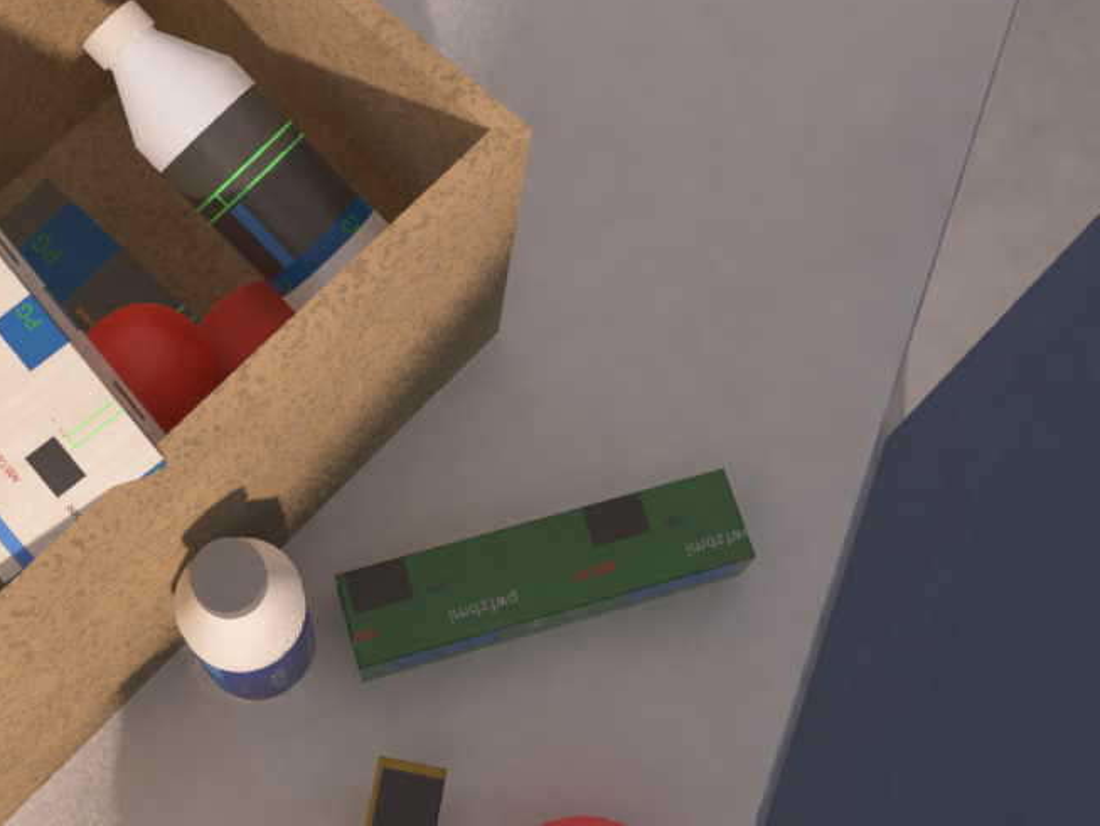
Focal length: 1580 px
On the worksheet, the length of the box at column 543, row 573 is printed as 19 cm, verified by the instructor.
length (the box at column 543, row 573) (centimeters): 19
